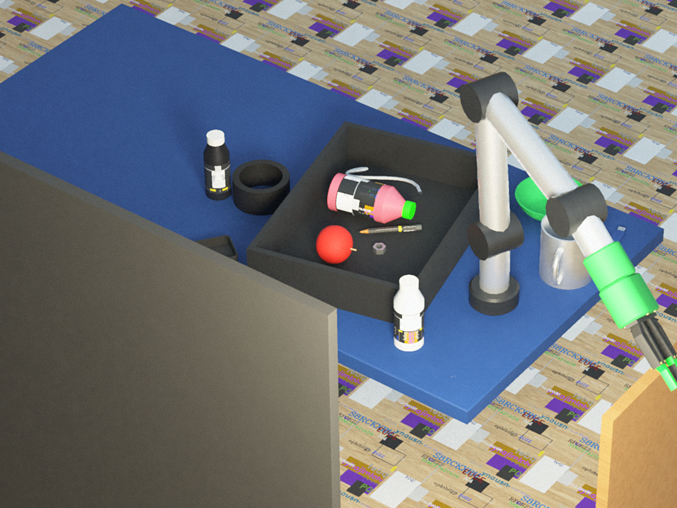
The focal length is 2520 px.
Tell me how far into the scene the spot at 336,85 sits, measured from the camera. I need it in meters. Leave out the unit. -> 6.27
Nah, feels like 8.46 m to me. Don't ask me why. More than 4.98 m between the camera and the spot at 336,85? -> yes
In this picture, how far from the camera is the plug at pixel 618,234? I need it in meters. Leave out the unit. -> 4.28
